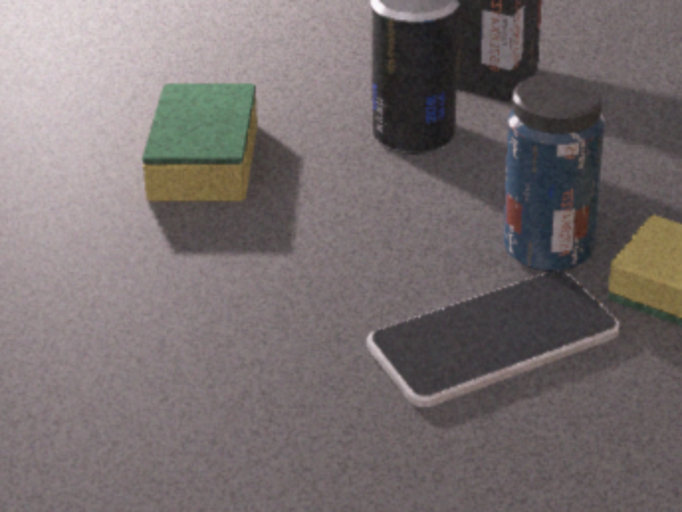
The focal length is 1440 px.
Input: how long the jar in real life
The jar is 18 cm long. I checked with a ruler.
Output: 18 cm.
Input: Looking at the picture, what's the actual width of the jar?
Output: 8.3 cm.
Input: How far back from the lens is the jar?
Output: 126.6 cm.
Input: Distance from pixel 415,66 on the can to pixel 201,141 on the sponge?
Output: 22.6 cm.
